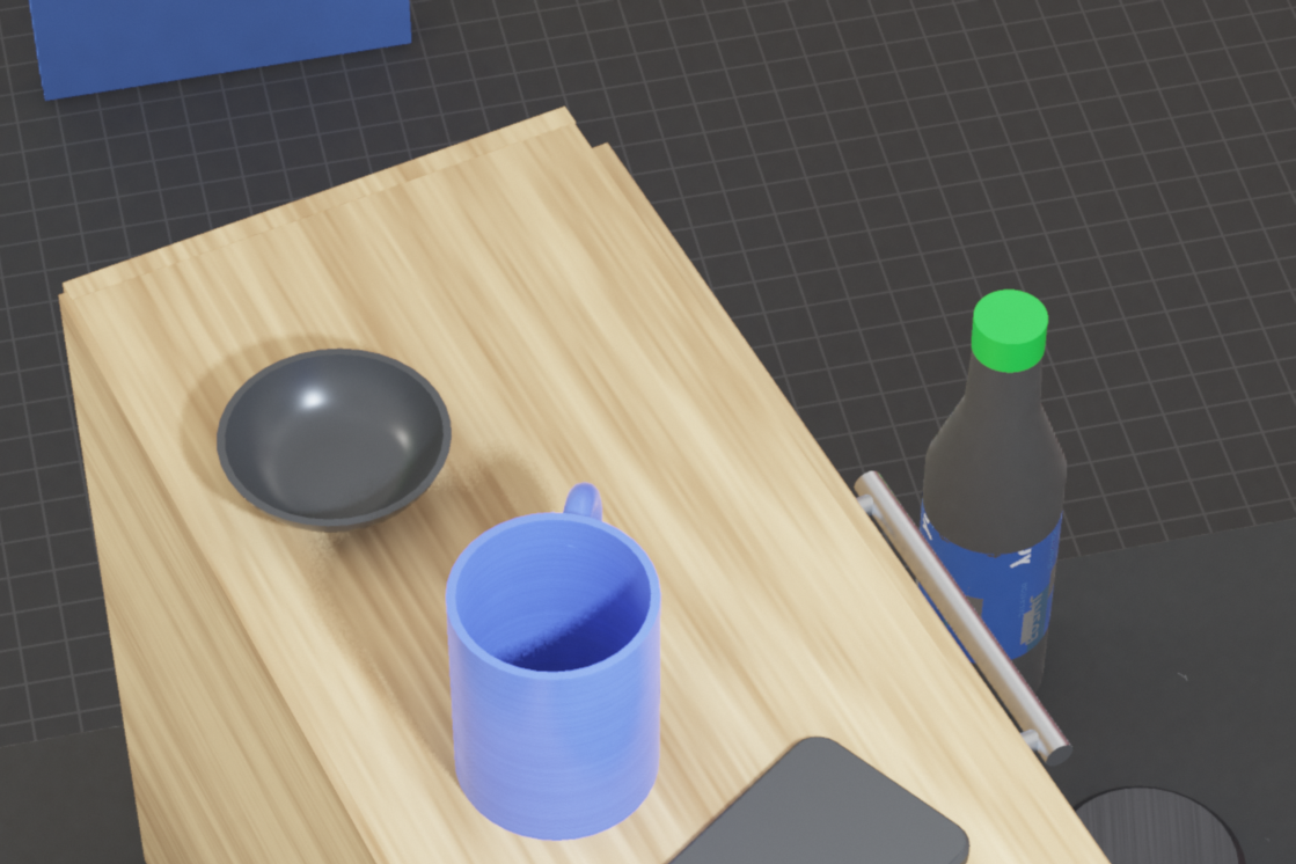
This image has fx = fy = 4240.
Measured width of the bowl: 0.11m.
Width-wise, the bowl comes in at 0.11m.
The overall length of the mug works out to 0.15m.
